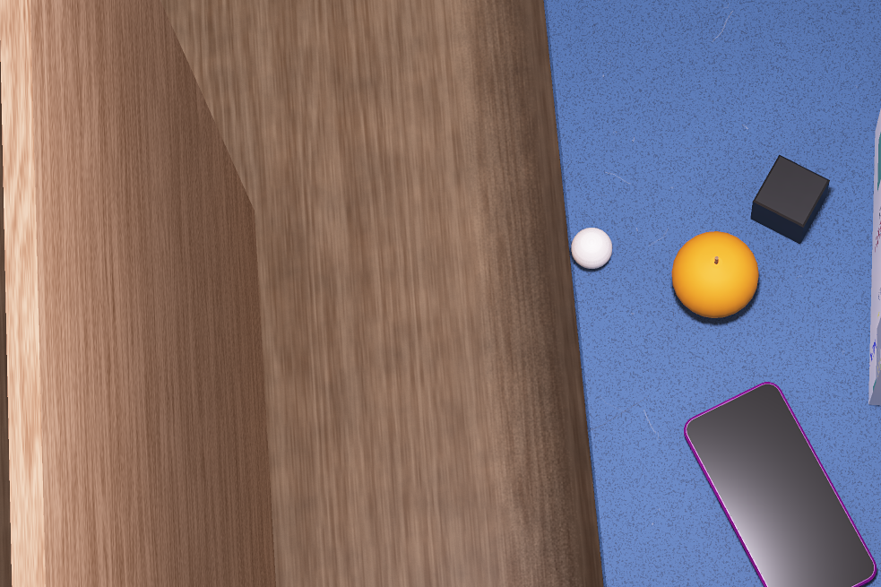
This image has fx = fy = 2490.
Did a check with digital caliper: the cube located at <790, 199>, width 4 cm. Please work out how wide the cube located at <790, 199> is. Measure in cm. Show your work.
Real size = 4.0 cm, as given
So the width is 4.0 cm.
